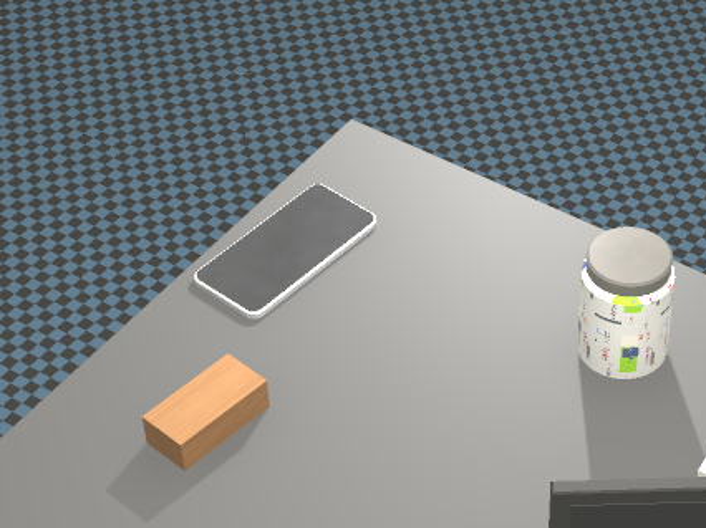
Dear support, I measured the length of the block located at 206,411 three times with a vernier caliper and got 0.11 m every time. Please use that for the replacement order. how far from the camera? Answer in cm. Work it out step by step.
Actual size ≈ 11.0 cm (your figure)
Opposite edges: (156, 449), (255, 373)
Size in the image = √((255 − 156)² + (449 − 373)²) = 125 px
Focal length ≈ 1960 px
Depth = focal length × actual size / size in the image = 1960 × 11.0 / 125 = 172.5 cm
